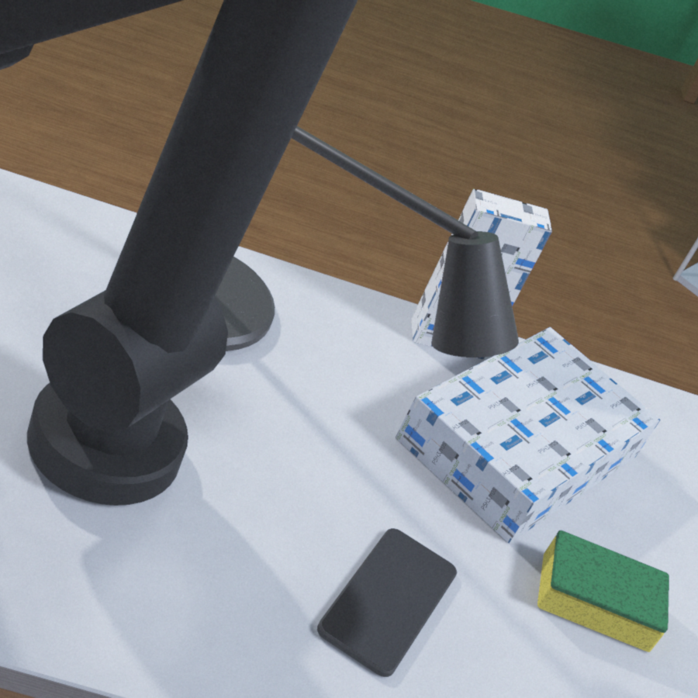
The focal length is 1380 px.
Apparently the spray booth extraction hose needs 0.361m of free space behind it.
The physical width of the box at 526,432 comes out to 0.165m.
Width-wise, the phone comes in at 0.072m.
